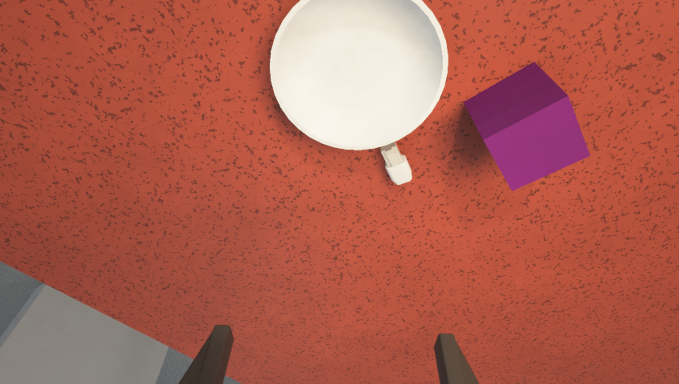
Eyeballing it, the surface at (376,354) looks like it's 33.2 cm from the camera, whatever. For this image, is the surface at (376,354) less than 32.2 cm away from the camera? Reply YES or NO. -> NO
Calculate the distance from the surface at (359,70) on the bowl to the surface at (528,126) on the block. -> 10.8 cm
